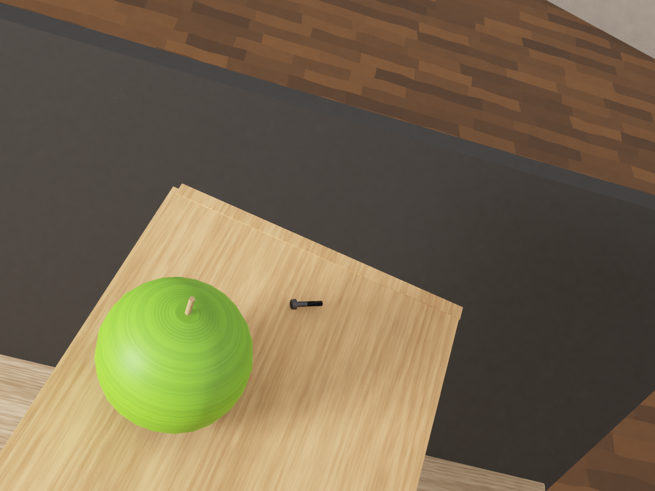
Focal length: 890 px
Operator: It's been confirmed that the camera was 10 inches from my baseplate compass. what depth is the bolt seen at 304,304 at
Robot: 19 inches
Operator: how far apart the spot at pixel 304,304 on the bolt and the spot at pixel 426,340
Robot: 3 inches
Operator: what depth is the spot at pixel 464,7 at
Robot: 131 inches
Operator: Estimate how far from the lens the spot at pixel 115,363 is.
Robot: 15 inches
